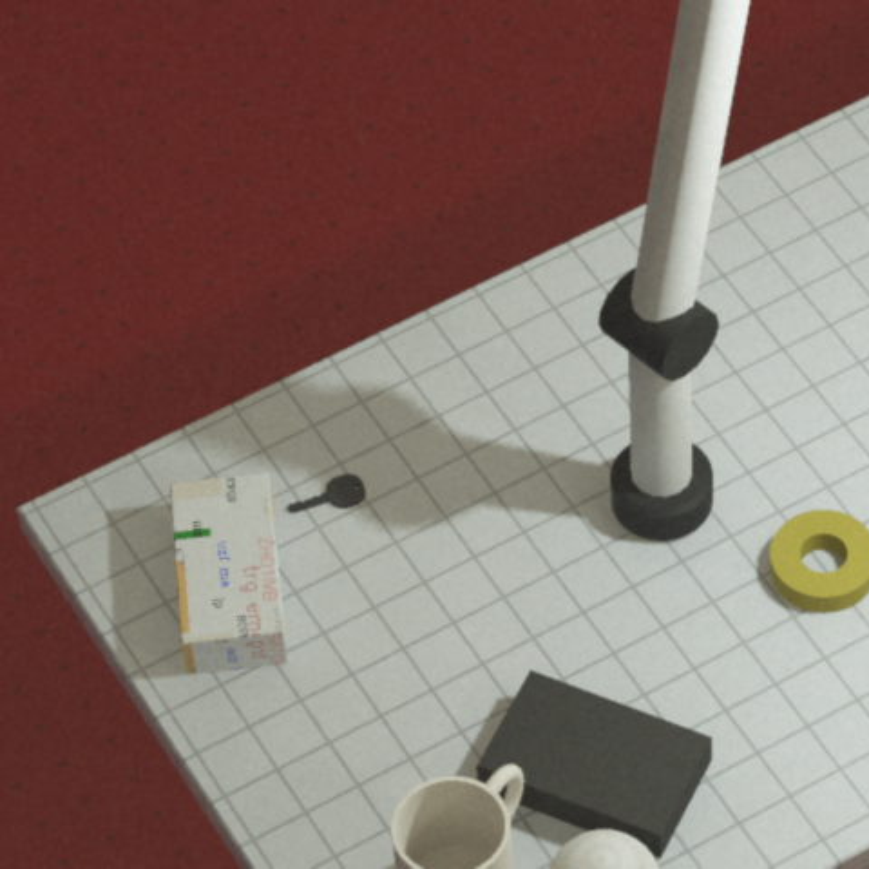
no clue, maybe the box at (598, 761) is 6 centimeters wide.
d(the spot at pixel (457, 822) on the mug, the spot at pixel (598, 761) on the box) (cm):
10
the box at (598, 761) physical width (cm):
9
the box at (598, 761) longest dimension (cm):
13
